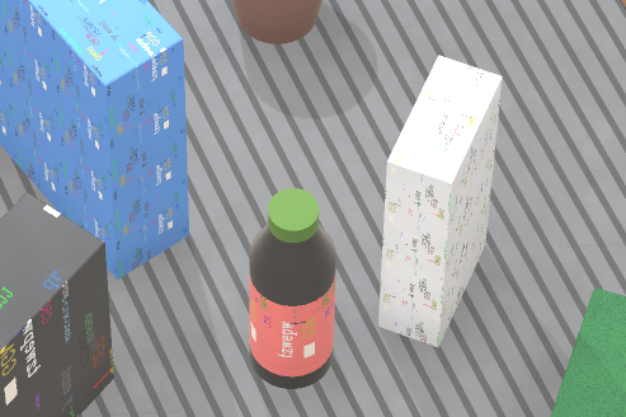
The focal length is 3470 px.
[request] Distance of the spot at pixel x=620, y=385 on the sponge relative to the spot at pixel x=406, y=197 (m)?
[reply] The distance is about 0.18 m.
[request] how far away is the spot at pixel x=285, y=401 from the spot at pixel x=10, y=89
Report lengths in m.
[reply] That's roughly 0.26 m.
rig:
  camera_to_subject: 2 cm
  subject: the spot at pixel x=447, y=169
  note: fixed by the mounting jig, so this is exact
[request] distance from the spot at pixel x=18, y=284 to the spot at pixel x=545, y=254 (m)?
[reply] It comes to 0.38 m.
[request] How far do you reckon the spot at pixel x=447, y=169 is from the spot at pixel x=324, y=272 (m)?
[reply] Estimated: 0.1 m.
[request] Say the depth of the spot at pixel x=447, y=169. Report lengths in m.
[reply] About 2.02 m, going by the photo. Is 2 cm a typo?
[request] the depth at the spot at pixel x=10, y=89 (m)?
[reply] Somewhere near 2.17 m.
